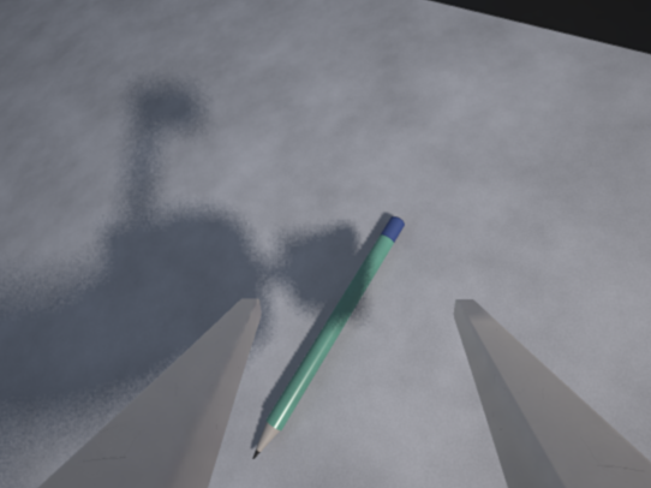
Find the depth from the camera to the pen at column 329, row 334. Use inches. About 8 in from the camera.
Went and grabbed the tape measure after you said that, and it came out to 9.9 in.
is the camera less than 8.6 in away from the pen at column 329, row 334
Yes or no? no
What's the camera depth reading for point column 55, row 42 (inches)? Depth: 22.1 in.
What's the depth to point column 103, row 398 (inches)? The depth is 11.4 in.
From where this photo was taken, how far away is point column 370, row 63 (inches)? Depth: 14.6 in.
